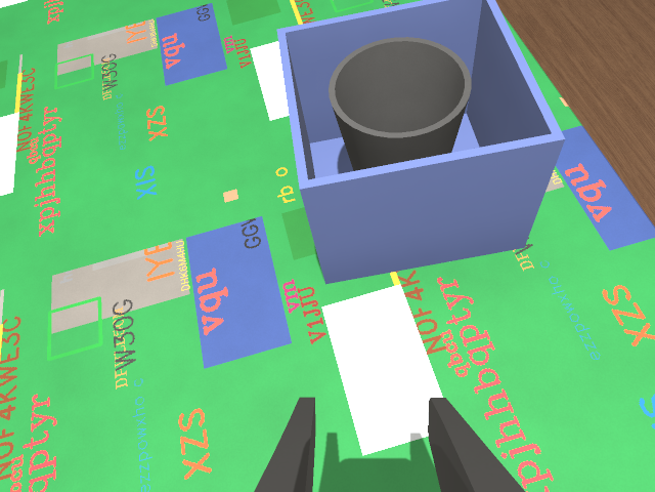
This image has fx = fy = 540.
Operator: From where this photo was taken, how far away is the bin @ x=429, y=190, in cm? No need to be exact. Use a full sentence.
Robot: The bin @ x=429, y=190 has a depth from the camera of 23 centimetres.
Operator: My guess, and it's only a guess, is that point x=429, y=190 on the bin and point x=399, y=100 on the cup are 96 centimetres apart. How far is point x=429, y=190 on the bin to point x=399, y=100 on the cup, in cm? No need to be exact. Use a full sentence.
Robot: As the crow flies, point x=429, y=190 on the bin to point x=399, y=100 on the cup is 8 centimetres.
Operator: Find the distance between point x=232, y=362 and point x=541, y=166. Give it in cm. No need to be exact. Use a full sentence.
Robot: A straight line from point x=232, y=362 to point x=541, y=166 would be 18 centimetres long.
